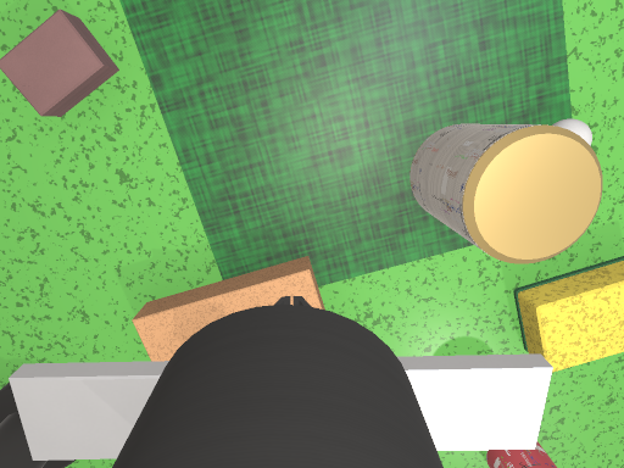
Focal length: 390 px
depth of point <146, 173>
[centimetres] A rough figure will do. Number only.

30

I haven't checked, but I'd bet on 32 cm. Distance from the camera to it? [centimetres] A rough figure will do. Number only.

30

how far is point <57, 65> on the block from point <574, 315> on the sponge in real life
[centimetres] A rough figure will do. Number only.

41

